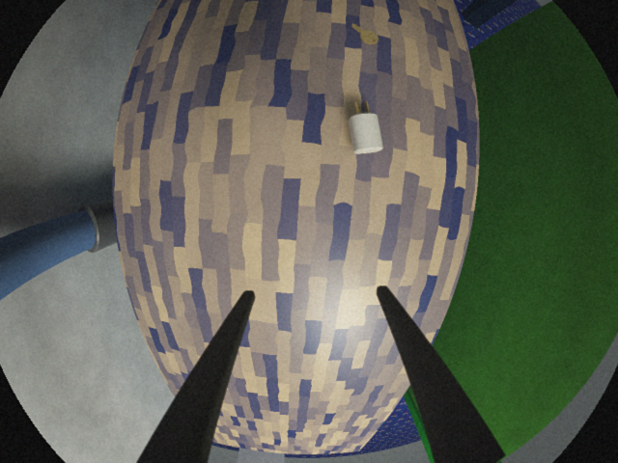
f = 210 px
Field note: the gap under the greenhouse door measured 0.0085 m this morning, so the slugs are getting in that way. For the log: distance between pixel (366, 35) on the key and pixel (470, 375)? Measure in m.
0.894 m.

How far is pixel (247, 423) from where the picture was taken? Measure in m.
0.371 m.

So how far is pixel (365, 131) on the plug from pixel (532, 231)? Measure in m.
0.529 m.

